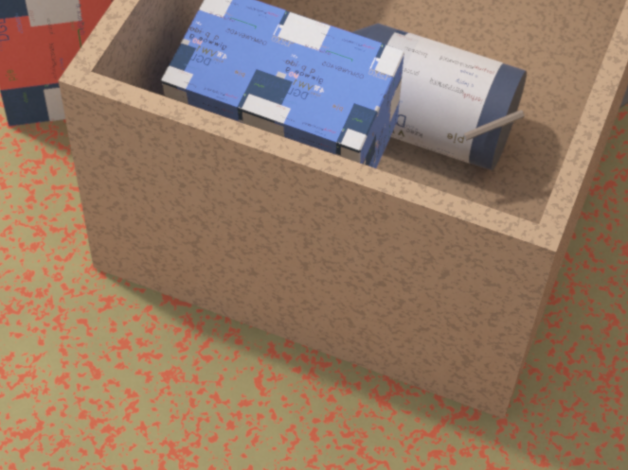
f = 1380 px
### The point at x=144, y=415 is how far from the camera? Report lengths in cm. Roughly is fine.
Roughly 78cm

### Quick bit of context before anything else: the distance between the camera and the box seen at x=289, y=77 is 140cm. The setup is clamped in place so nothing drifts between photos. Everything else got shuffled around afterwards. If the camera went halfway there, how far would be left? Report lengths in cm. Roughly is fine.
70cm

